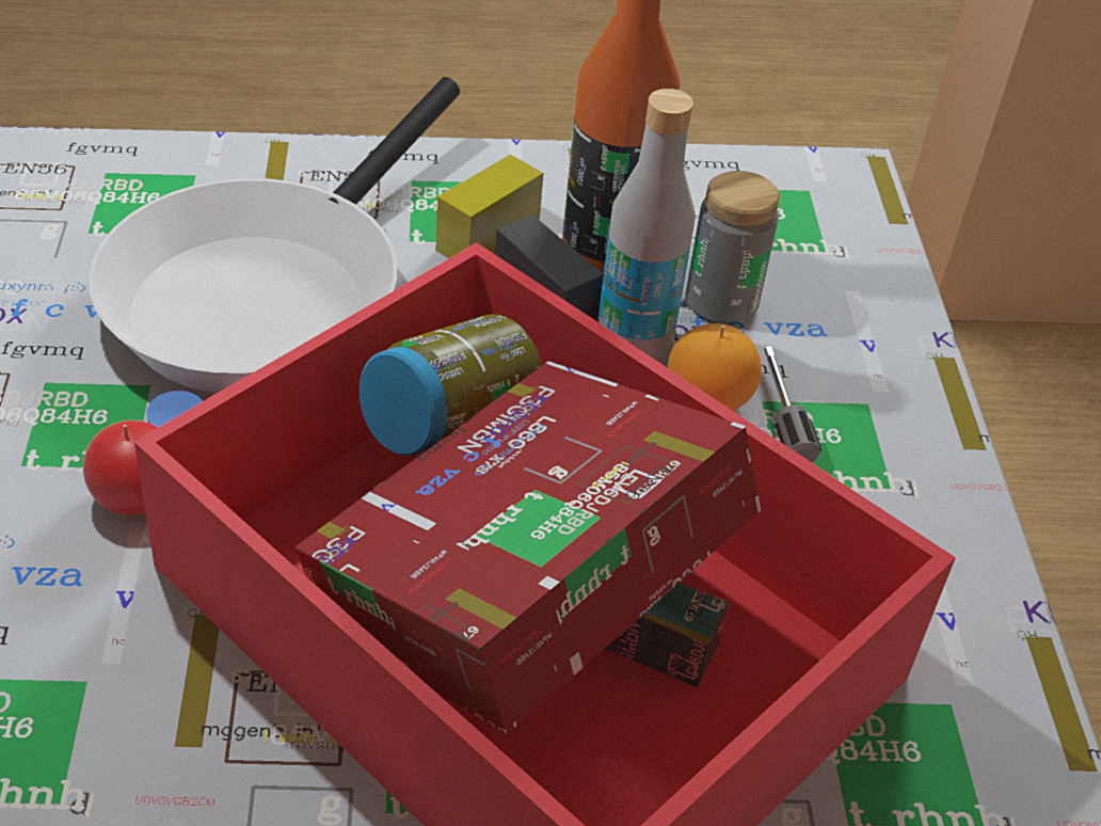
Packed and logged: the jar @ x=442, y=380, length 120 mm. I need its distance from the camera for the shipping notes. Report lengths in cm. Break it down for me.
Physical size ≈ 12.0 cm (your figure)
Edge pixels: (368, 426), (512, 320)
Apparent size = √((512 - 368)² + (426 - 320)²) = 179 px
Focal length ≈ 1530 px
Depth = focal length · physical size / apparent size = 1530 · 12.0 / 179 = 102.6 cm
